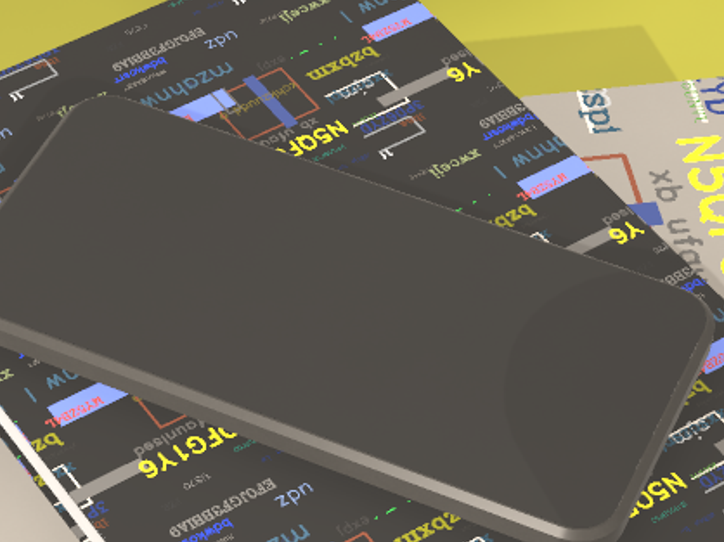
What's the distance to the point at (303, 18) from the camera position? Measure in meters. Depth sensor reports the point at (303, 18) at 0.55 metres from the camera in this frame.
0.55
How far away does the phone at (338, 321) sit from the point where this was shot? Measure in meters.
0.49
